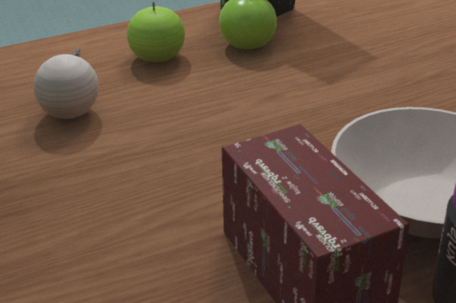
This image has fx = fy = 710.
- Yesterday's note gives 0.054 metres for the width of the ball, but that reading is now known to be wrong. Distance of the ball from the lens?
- 0.686 metres
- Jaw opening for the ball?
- 0.063 metres
